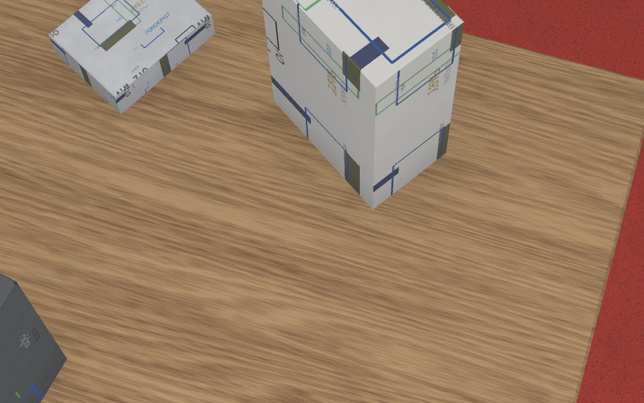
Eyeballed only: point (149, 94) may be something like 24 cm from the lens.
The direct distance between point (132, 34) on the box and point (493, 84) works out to 24 cm.
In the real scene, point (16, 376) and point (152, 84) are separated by 23 cm, point to point.
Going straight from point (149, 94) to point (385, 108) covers 22 cm.
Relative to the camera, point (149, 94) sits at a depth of 92 cm.
